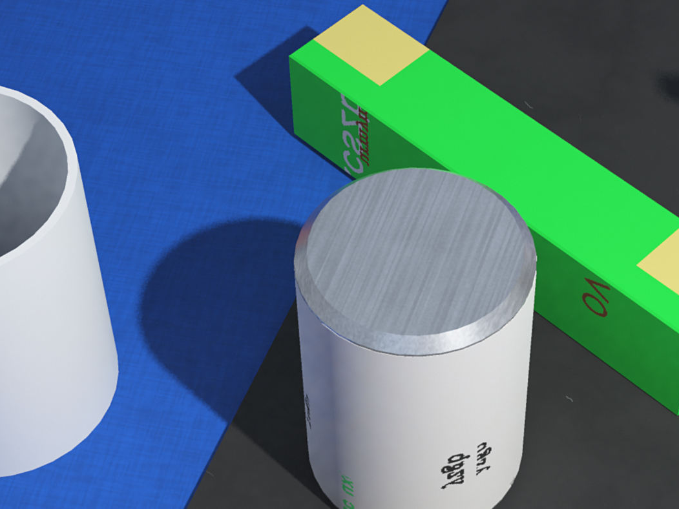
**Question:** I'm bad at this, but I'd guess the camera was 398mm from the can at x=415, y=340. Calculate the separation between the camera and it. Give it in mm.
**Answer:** 557

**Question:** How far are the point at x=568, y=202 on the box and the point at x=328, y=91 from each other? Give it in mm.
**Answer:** 106

